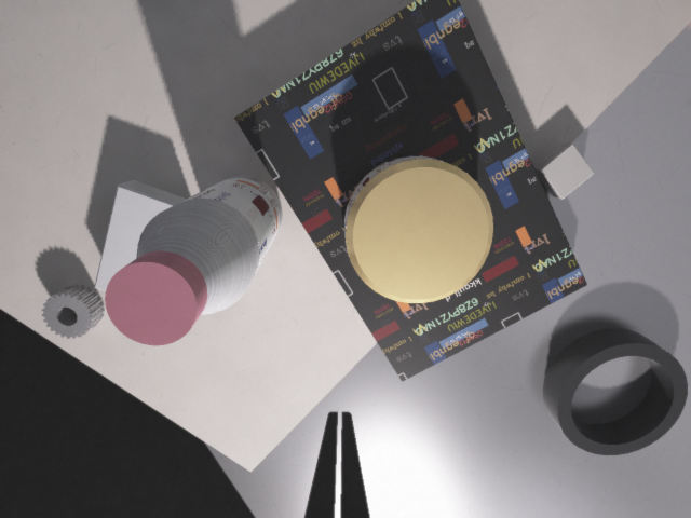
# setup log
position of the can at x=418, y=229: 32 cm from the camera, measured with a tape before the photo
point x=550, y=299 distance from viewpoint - 38.8 cm.
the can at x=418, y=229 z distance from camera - 32 cm.
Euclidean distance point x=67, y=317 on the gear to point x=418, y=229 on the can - 32.5 cm.
